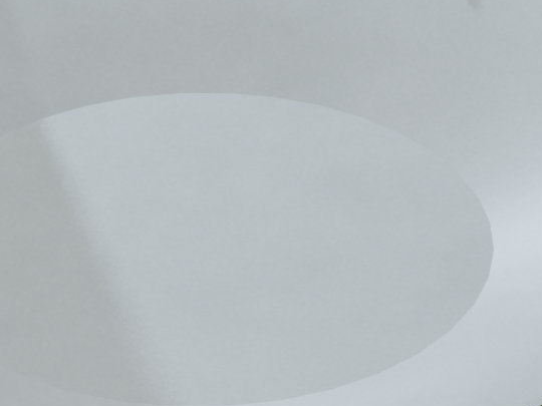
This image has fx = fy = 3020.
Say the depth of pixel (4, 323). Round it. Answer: 0.53 m
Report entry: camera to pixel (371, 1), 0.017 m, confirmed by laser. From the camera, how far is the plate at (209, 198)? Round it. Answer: 0.57 m
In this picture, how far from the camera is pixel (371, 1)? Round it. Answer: About 0.62 m, going by the photo. Is 0.017 m a typo?
